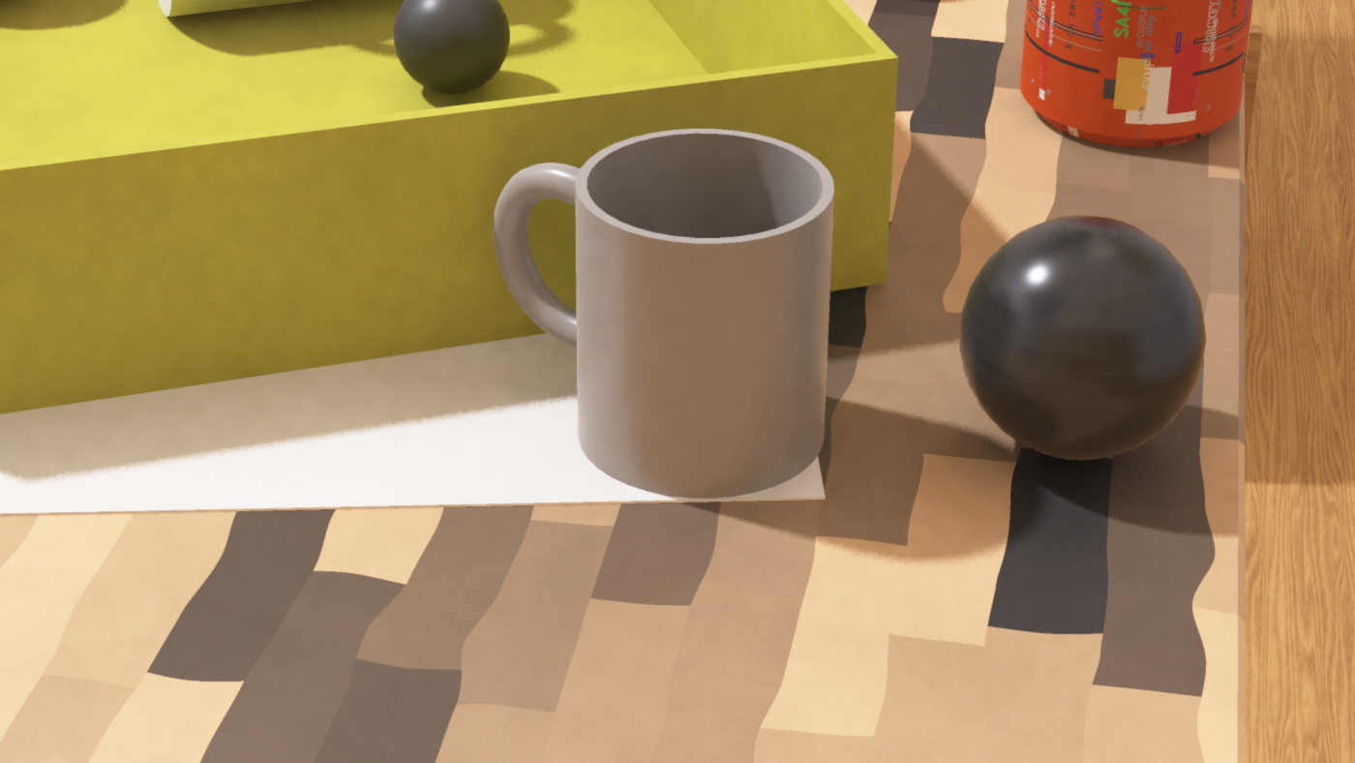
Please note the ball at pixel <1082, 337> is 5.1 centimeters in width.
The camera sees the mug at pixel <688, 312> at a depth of 57.8 centimeters.
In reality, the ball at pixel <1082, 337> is 5.1 centimeters wide.
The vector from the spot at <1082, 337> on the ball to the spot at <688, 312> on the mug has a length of 8.1 centimeters.
